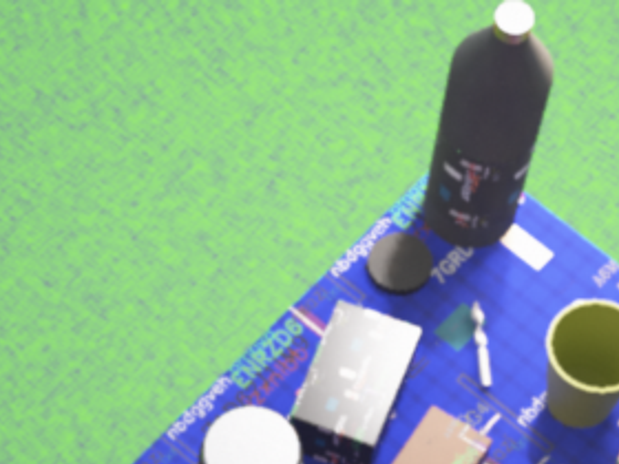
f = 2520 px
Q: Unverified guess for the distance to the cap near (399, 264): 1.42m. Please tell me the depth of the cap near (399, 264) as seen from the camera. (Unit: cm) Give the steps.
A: True size ≈ 5.9 cm
Endpoints: (368, 264), (432, 264)
Size in pixels = 432 − 368 = 64 px
Distance from the camera = focal length × true size / size in pixels = 2520 × 5.9 / 64 = 232.3 cm
